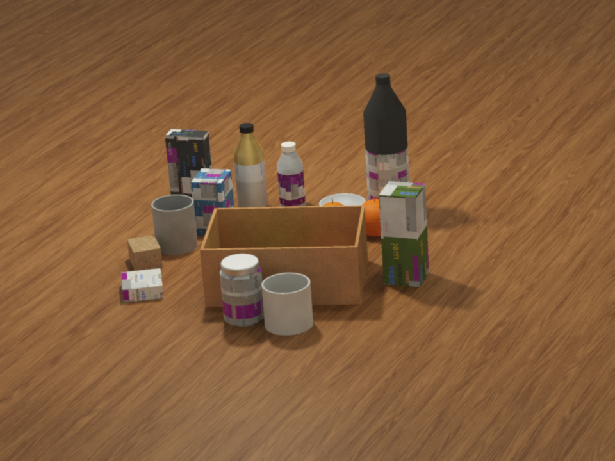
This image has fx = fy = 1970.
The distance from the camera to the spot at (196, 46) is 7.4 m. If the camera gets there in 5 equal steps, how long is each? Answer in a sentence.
It works out to 1.48 m.
